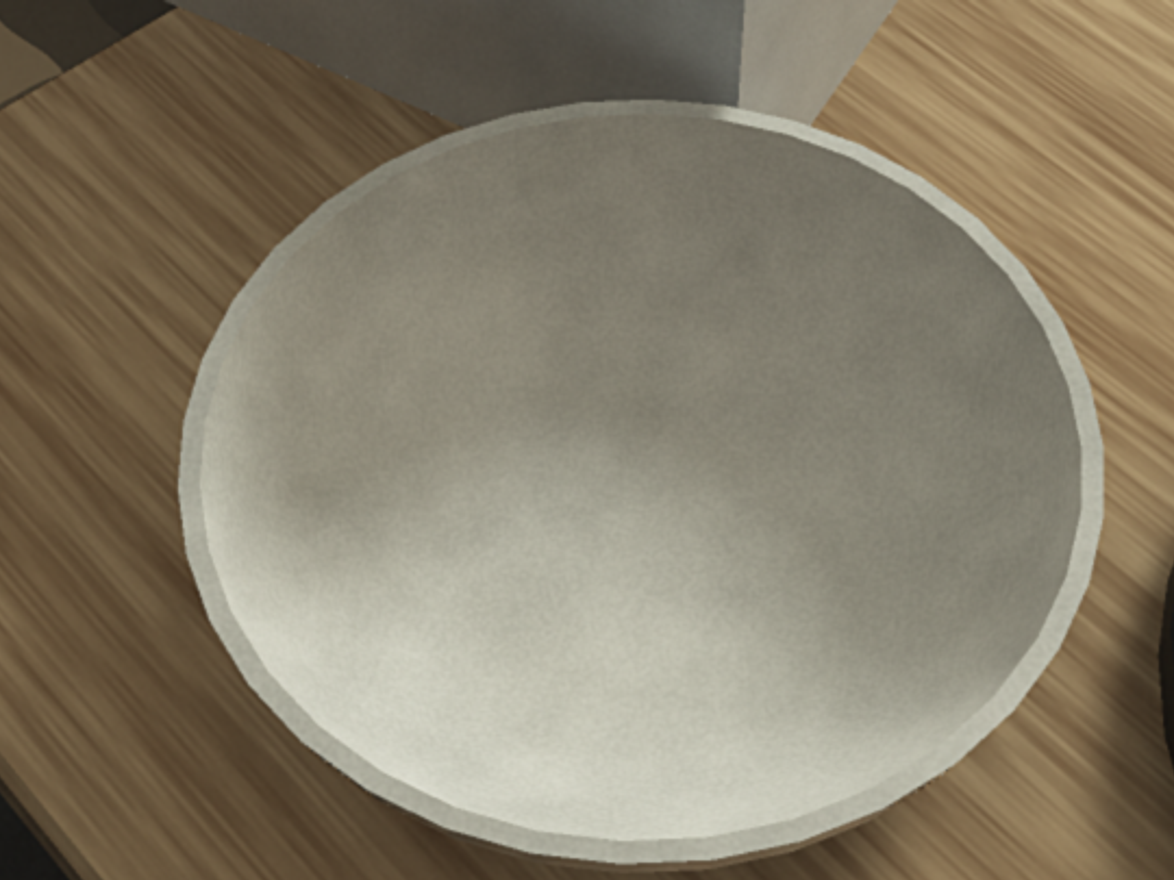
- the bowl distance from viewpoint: 30.7 cm
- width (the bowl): 12.5 cm
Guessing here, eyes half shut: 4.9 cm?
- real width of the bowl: 12.5 cm
